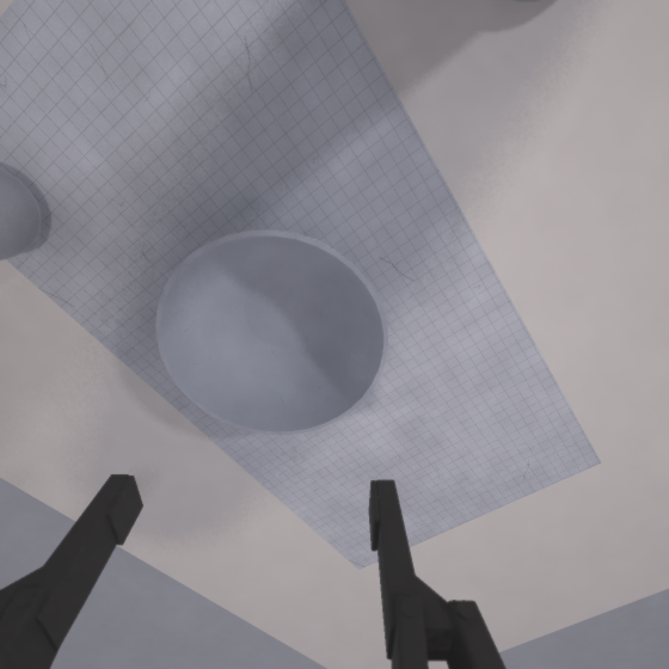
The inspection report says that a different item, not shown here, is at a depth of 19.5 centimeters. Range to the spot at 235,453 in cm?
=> 35.3 centimeters.
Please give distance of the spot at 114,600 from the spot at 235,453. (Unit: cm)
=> 202.1 centimeters.
